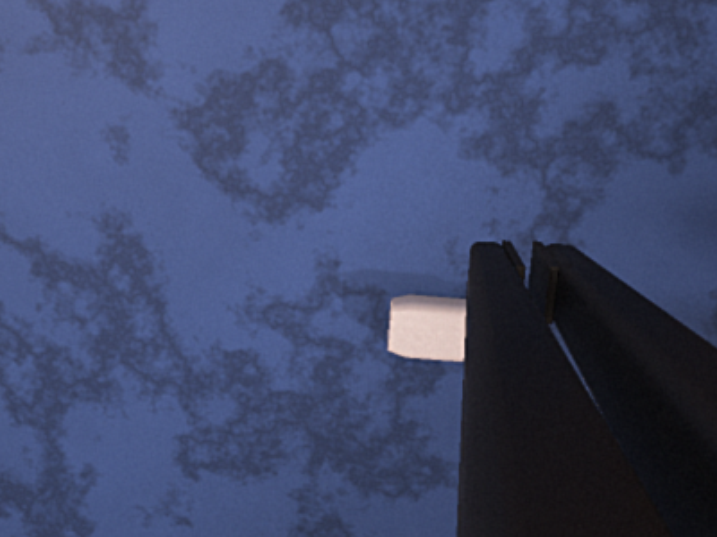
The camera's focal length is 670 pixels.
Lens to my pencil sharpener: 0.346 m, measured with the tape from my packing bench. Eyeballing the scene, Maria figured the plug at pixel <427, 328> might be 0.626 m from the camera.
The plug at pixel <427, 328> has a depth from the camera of 0.227 m.
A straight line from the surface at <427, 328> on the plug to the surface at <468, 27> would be 0.099 m long.
